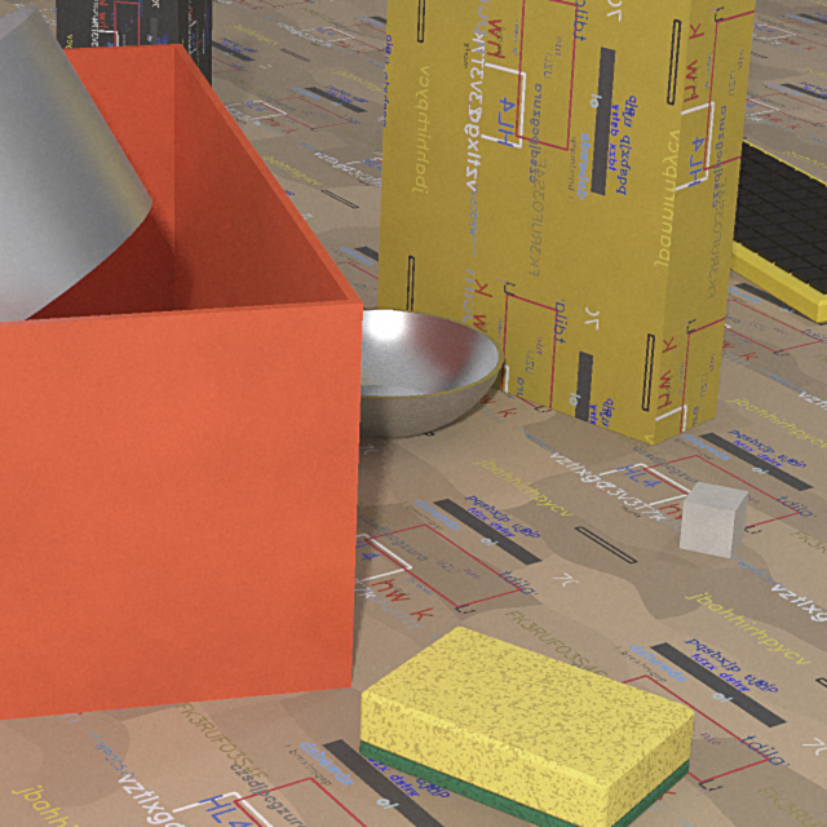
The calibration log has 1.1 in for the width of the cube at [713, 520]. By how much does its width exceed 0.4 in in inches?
0.7 in
